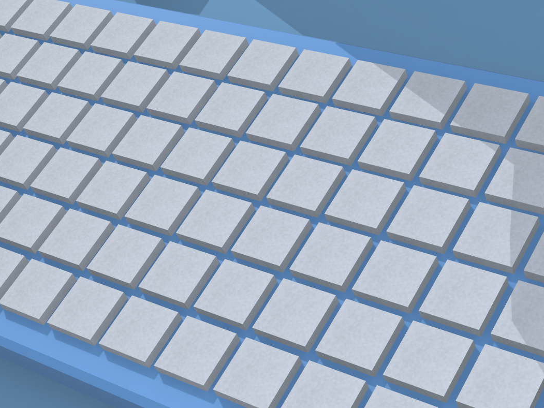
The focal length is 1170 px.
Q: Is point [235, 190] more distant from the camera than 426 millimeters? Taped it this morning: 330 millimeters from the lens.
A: No
